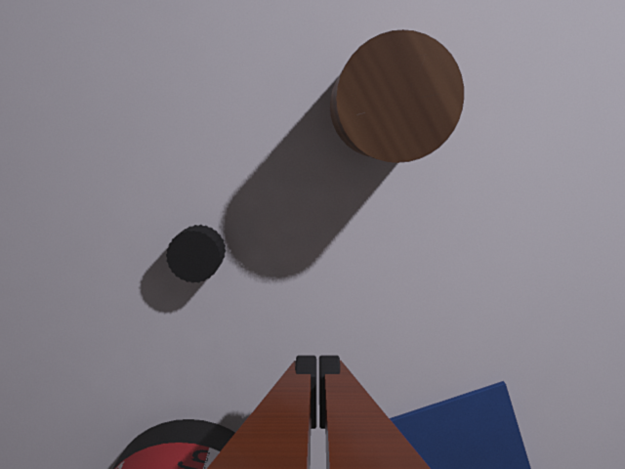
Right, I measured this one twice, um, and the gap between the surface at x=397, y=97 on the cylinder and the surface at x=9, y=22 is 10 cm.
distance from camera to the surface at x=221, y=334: 13.6 cm
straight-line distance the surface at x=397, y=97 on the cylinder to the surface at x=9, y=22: 10 cm
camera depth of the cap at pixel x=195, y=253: 12.2 cm
